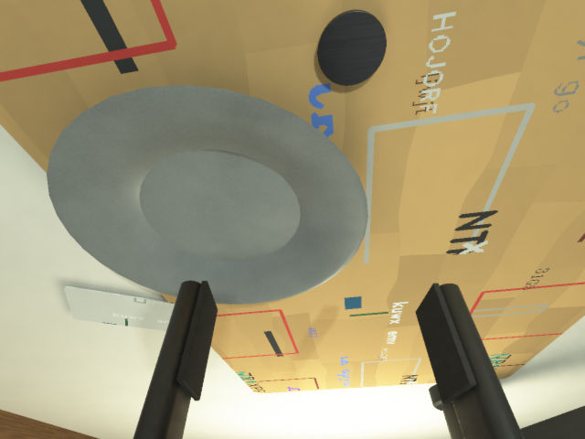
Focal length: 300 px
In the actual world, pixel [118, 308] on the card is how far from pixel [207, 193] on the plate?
~15.4 cm.
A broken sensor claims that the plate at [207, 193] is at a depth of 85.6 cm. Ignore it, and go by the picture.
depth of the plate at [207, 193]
~14.5 cm.
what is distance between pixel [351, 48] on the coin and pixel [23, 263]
~23.2 cm.
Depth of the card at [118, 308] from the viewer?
~23.4 cm.
